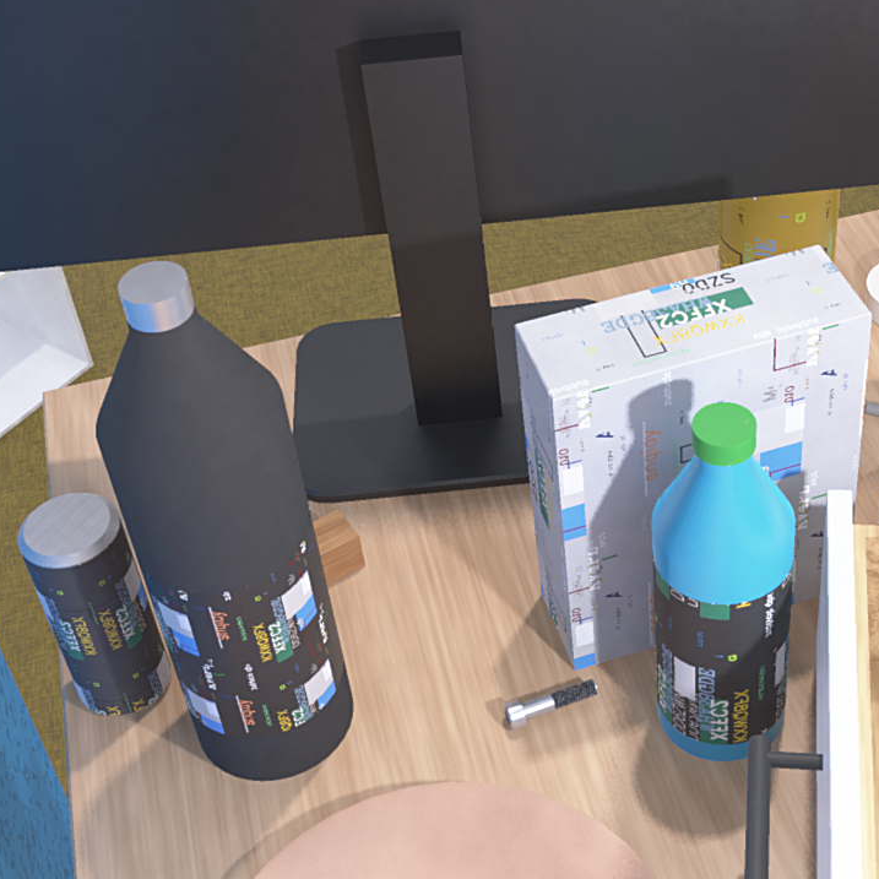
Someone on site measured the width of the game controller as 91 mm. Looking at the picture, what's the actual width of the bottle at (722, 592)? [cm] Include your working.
Distance ≈ 83.2 cm
Edge pixels: (654, 581), (791, 581)
Span in the image = 791 - 654 = 137 px
Focal length ≈ 1690 px
Actual span = distance * span in the image / focal length = 83.2 * 137 / 1690 = 6.7 cm
